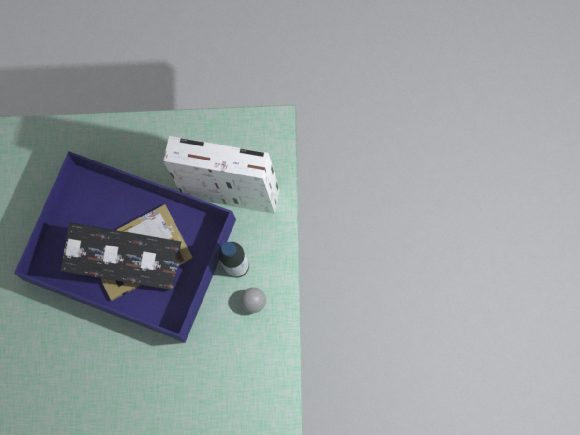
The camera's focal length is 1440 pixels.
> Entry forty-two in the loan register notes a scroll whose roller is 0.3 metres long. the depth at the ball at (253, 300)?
3.13 metres
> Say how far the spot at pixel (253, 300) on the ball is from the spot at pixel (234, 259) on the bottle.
0.11 metres
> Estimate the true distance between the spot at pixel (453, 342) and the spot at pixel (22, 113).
1.36 metres
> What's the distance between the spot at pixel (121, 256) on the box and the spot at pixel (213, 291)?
0.22 metres
